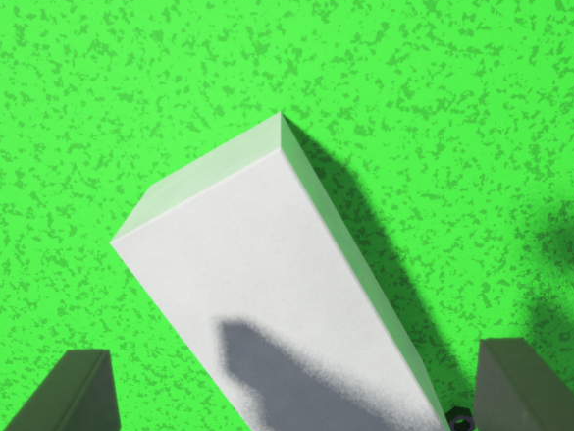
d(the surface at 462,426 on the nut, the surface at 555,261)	9.7 cm
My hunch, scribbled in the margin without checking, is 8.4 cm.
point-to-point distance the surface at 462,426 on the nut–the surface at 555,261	9.7 cm
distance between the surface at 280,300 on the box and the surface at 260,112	8 cm
